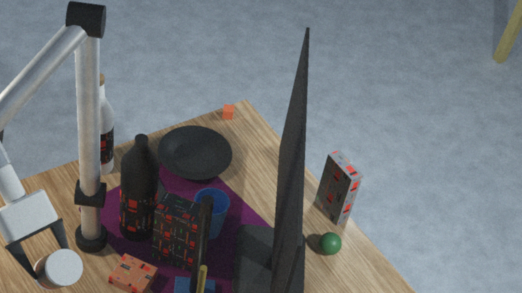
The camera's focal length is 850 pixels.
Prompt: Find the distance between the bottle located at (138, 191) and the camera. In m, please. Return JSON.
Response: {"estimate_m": 1.92}

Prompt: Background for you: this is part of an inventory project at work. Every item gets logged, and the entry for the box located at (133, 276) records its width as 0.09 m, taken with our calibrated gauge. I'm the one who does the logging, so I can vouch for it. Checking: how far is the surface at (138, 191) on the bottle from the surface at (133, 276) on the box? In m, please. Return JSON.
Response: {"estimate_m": 0.19}

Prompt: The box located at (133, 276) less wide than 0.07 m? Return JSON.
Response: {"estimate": false}

